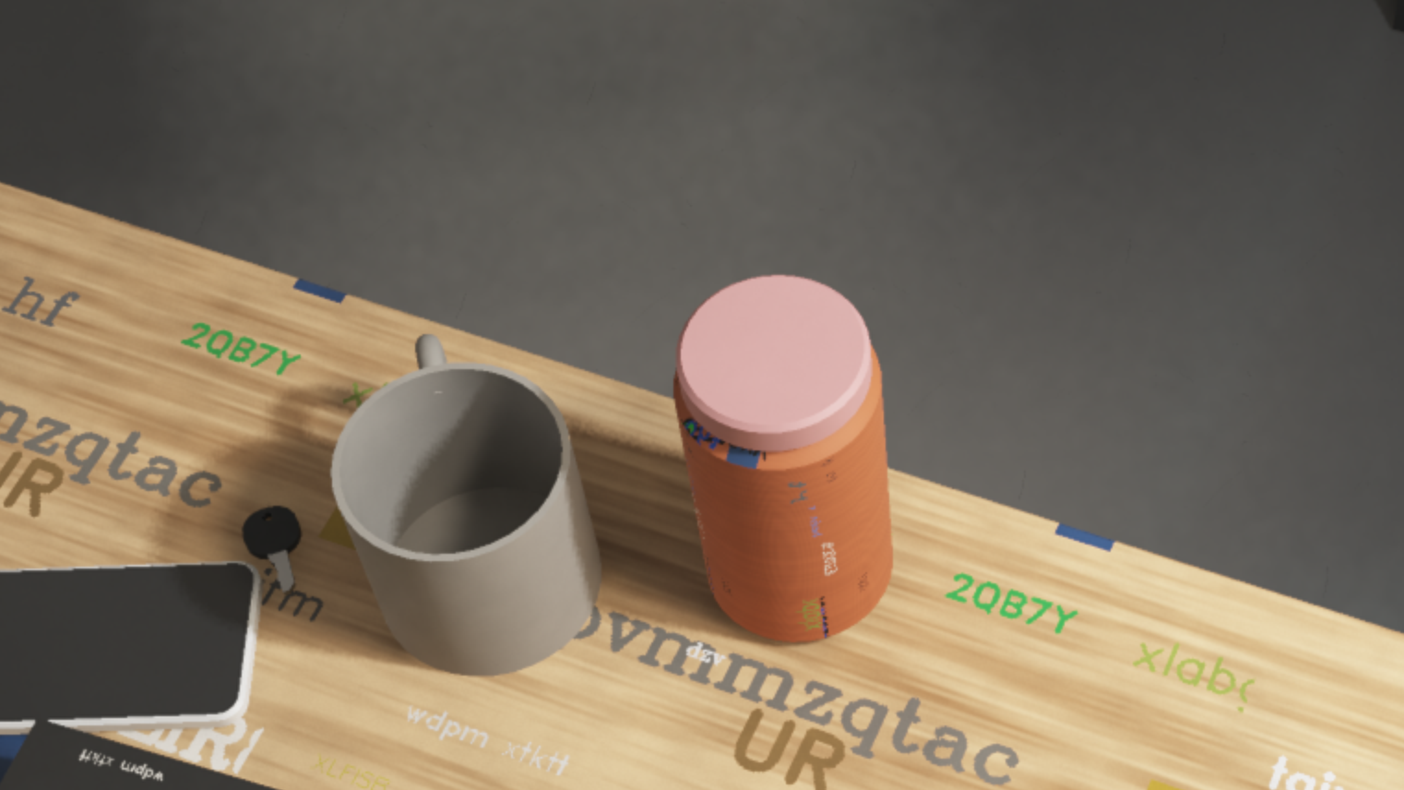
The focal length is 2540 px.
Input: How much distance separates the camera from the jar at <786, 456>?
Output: 868 millimetres
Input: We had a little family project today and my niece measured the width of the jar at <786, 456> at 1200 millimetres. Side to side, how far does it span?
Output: Roughly 70 millimetres. The 1200 millimetres figure must have the wrong number or unit.
